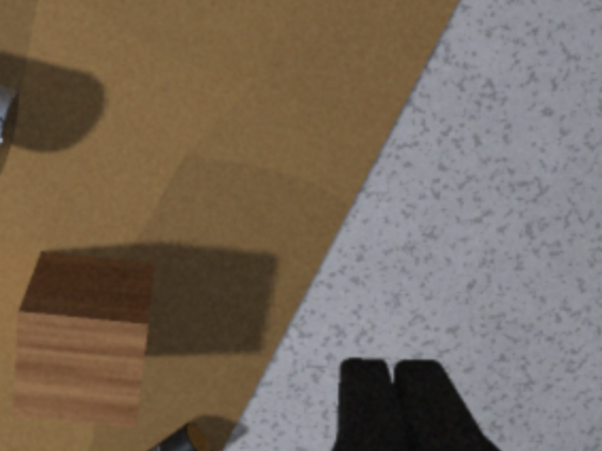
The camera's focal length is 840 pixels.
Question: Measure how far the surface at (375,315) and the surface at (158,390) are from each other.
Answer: about 0.08 meters

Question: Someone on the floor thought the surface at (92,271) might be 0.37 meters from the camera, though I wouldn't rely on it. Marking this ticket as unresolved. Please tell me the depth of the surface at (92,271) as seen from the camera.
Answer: about 0.26 meters

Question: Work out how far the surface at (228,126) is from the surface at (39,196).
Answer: about 0.06 meters

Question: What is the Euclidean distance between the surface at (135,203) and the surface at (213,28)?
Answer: about 0.06 meters

